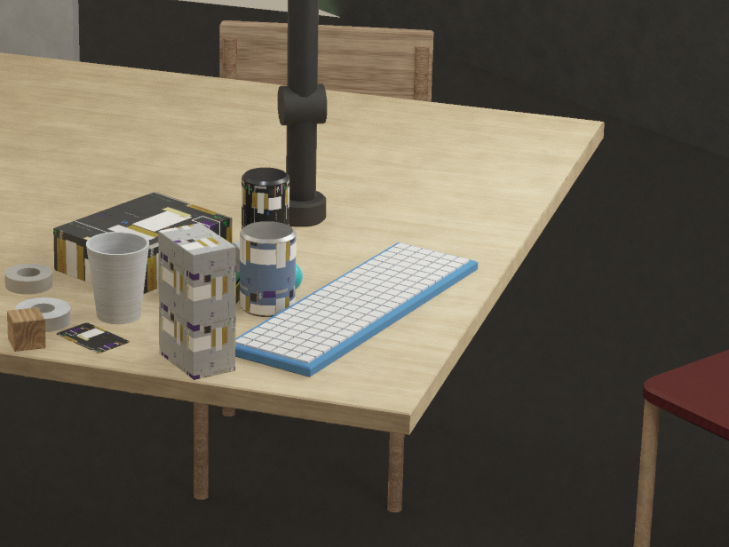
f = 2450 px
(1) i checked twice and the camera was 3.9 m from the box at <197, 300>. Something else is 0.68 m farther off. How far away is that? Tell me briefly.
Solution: It works out to 4.58 m.
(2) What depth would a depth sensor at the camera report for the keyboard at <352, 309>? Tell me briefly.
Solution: 4.18 m.
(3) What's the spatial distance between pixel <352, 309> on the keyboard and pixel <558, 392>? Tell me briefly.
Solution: Straight line: 2.74 m.
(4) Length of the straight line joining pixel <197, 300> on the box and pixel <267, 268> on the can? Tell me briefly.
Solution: It comes to 0.28 m.
